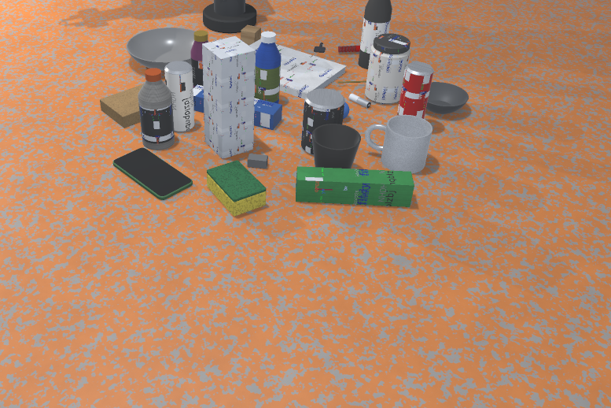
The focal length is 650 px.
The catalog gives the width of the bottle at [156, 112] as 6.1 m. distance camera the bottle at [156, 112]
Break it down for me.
6.1 m can't be right, so I'll go by the picture.
Actual size ≈ 6.1 cm
Opposite edges: (139, 110), (172, 107)
Size in pixels = √((172 − 139)² + (110 − 107)²) = 33 px
Depth = focal length × actual size ÷ size in pixels = 650 × 6.1 ÷ 33 = 120.2 cm
